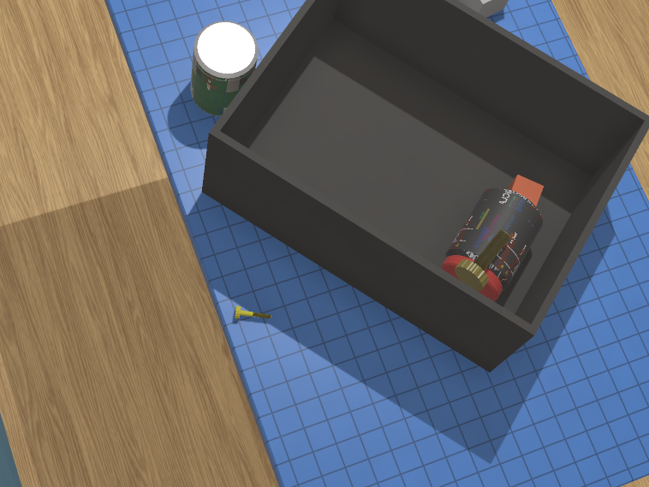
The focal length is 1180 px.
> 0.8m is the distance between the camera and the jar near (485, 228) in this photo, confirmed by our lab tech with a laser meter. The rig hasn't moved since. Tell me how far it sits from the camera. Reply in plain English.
The distance between the lens and the jar near (485, 228) is 0.8m.
